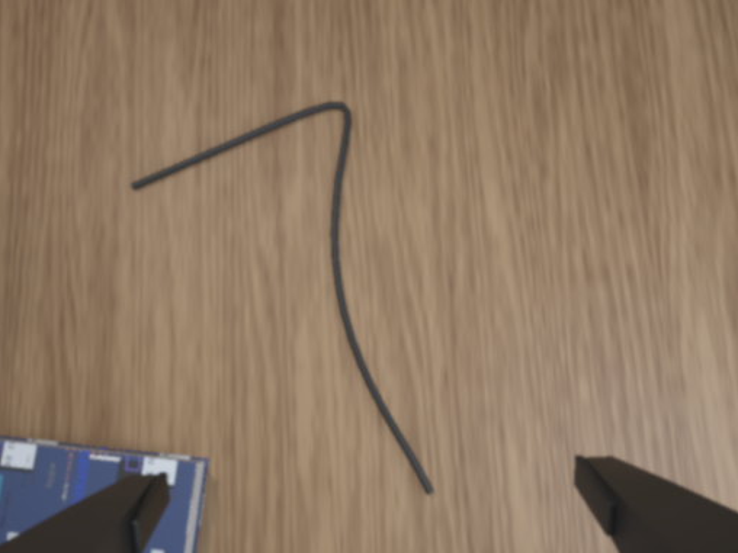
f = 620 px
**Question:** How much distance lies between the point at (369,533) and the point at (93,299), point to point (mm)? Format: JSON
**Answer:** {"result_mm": 203}

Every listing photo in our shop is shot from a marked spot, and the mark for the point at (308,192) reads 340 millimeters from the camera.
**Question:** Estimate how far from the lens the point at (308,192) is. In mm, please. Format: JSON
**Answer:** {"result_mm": 340}

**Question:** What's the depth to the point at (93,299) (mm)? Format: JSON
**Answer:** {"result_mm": 335}

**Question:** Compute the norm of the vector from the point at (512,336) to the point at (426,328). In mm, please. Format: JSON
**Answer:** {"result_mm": 44}

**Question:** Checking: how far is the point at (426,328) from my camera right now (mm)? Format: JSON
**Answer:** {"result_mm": 323}

